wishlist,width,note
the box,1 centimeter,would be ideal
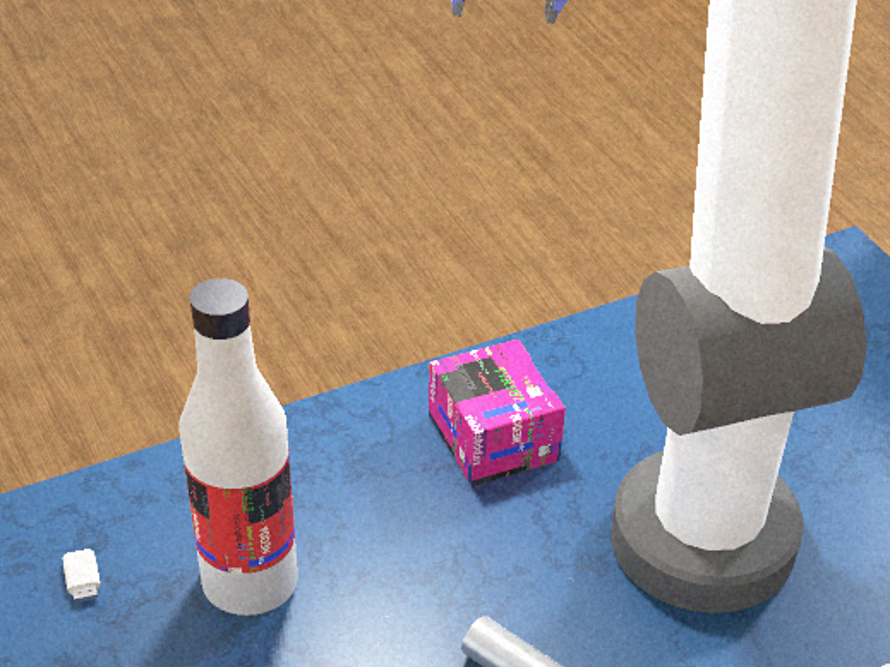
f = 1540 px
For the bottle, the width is 5.8 centimeters.
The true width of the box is 8.6 centimeters.
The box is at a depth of 102.7 centimeters.
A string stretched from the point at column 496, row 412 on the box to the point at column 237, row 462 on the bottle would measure 21.8 centimeters.
